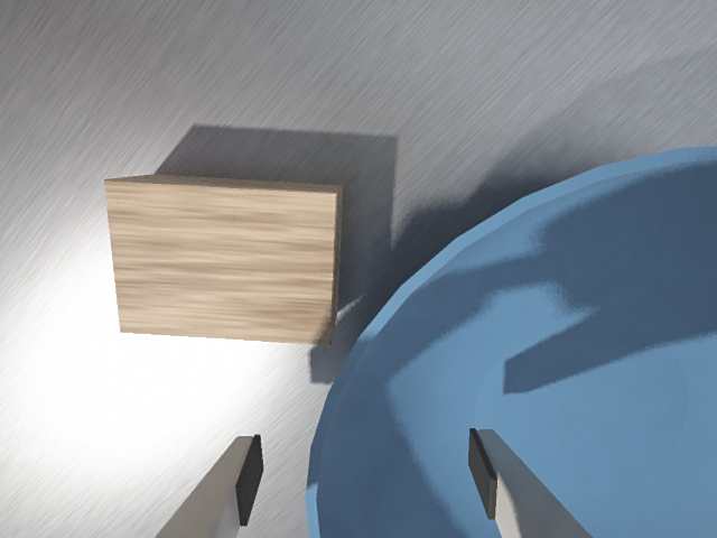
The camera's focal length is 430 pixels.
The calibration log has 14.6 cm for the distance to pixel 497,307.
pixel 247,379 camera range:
16.3 cm
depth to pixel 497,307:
14.6 cm
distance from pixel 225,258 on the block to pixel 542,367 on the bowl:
11.6 cm
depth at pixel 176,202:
11.8 cm
